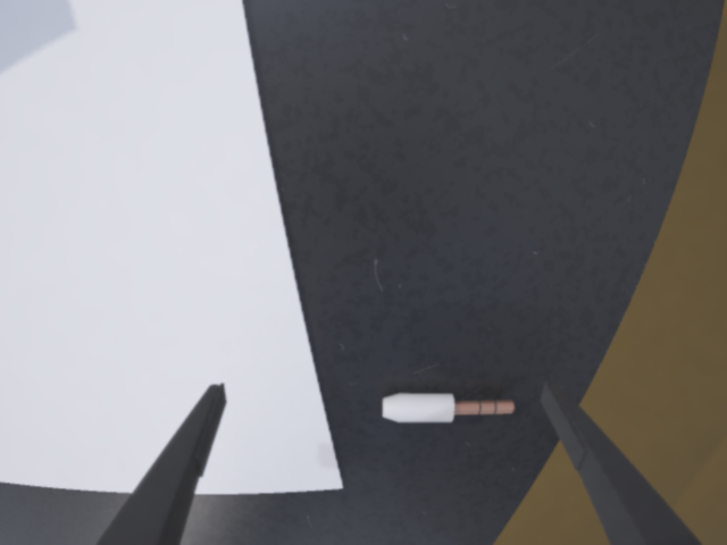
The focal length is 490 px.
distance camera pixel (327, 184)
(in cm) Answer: Approximately 18.2 cm
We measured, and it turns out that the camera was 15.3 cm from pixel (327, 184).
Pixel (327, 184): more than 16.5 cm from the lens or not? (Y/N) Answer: N
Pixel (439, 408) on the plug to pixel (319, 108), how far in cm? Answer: Approximately 11.3 cm
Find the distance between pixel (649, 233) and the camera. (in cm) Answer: Approximately 16 cm
